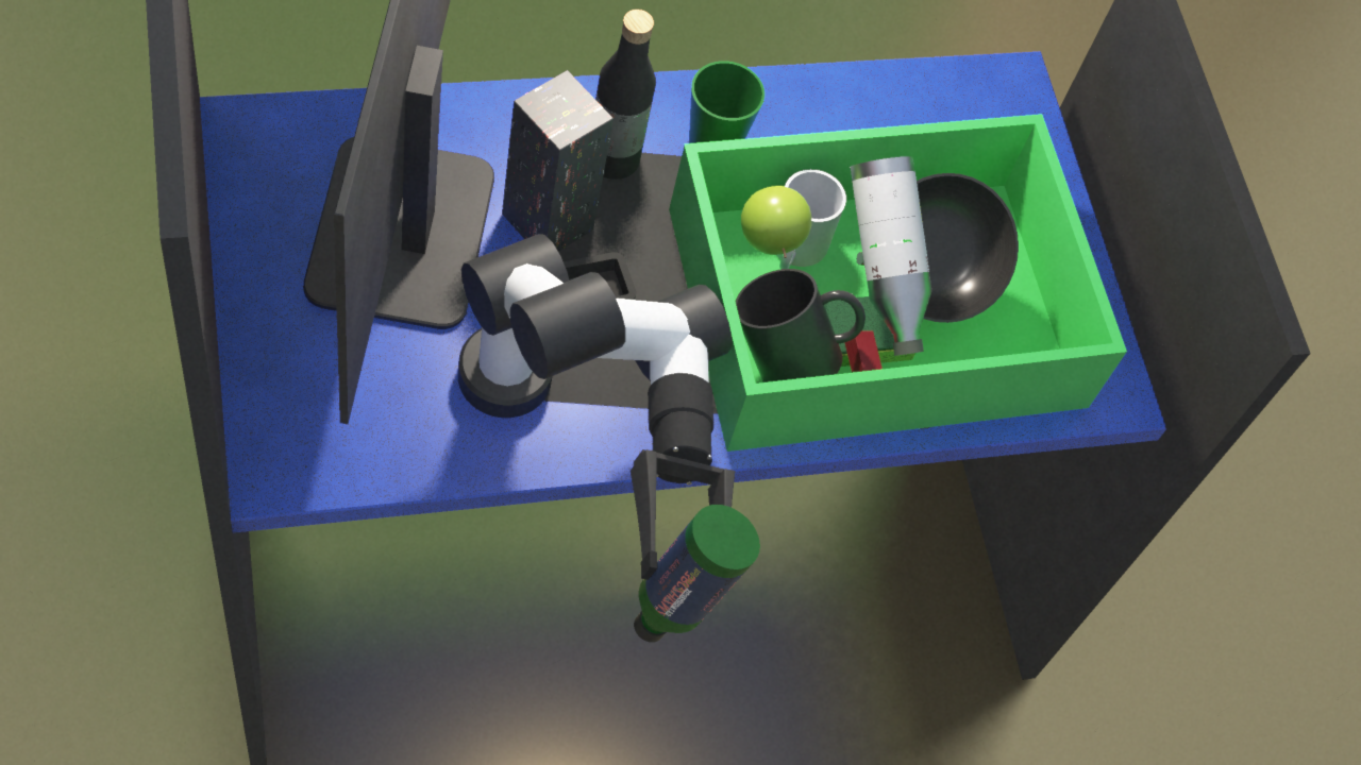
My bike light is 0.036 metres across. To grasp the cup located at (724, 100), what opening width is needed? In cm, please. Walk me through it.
Depth ≈ 209.3 cm
Edge pixels: (691, 102), (762, 102)
Apparent size = 762 - 691 = 71 px
Focal length ≈ 1920 px
Actual size = depth · apparent size / focal length = 209.3 · 71 / 1920 = 7.7 cm
